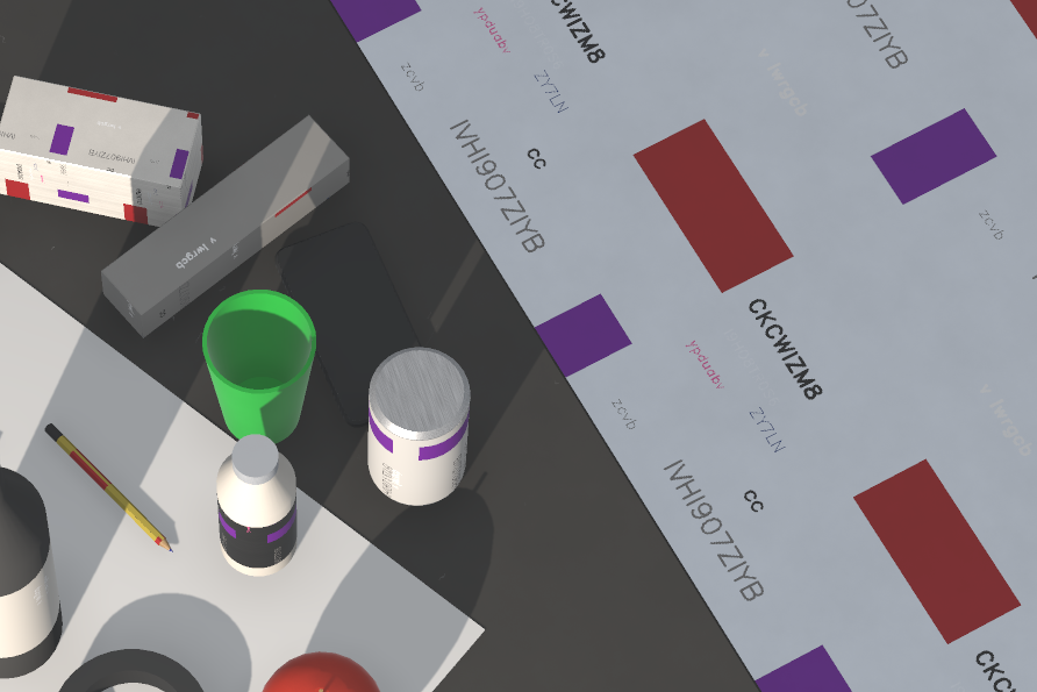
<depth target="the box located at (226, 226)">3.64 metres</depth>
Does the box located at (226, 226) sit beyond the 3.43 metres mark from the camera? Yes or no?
yes
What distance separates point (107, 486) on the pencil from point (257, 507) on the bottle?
0.18 metres
